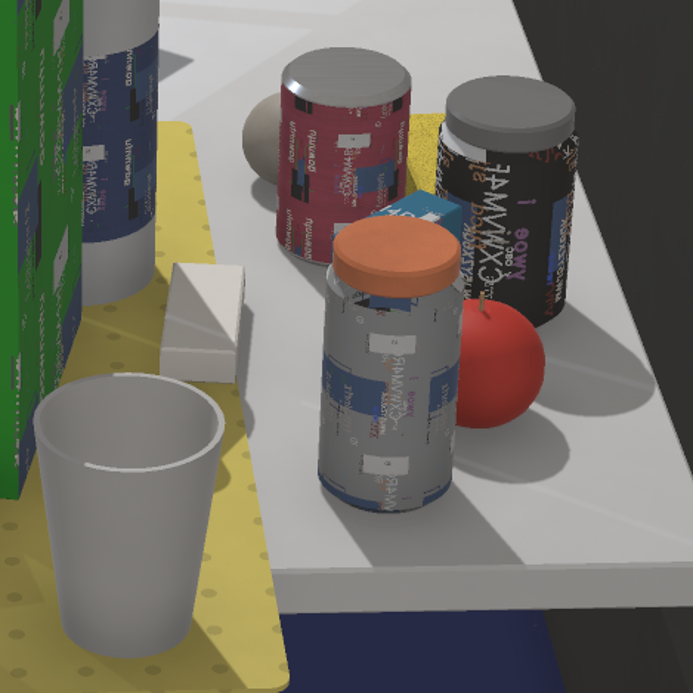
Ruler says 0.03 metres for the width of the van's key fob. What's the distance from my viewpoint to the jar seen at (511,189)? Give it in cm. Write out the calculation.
Physical size ≈ 7.5 cm
Opposite edges: (435, 194), (572, 205)
Apparent size = √((572 - 435)² + (205 - 194)²) = 137 px
Focal length ≈ 3420 px
Distance = focal length × physical size / apparent size = 3420 × 7.5 / 137 = 187.2 cm
